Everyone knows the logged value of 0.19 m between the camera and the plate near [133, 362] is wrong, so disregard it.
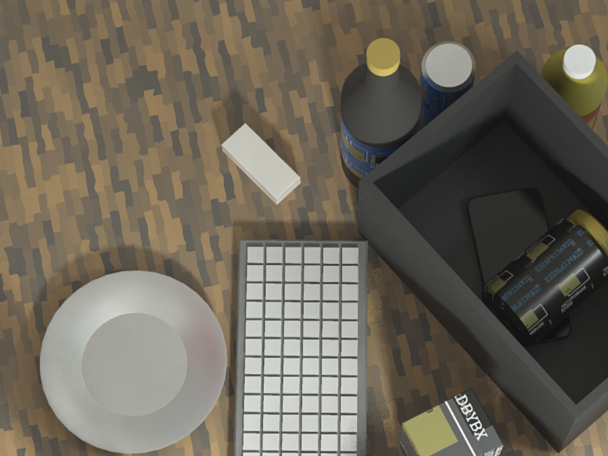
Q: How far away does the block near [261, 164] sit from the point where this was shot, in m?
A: approximately 2.27 m
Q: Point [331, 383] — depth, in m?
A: approximately 2.21 m
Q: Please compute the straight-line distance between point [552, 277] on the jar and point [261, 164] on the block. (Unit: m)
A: approximately 0.32 m
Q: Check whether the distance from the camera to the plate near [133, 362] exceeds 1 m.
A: yes
